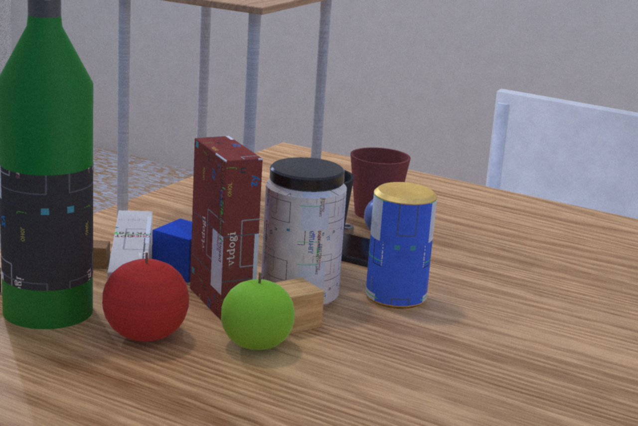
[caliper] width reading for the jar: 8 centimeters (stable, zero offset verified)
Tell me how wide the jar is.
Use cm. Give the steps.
Real span = 8.0 cm, as given
So the width is 8.0 cm.
